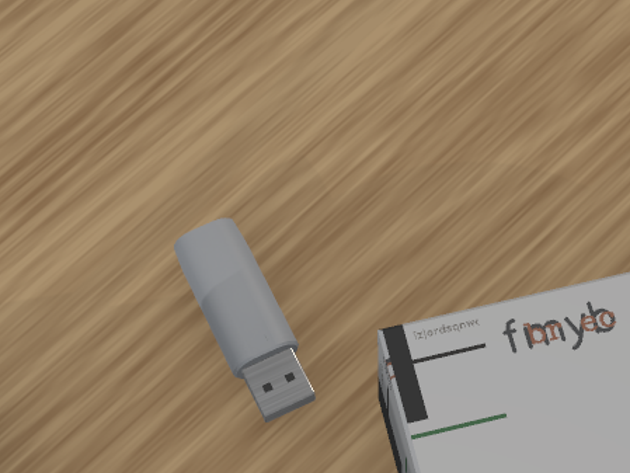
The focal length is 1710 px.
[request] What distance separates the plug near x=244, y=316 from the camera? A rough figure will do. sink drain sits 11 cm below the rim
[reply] Roughly 37 cm from the viewpoint.
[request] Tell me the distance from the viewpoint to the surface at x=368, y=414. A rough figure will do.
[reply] I'd estimate 37 cm.
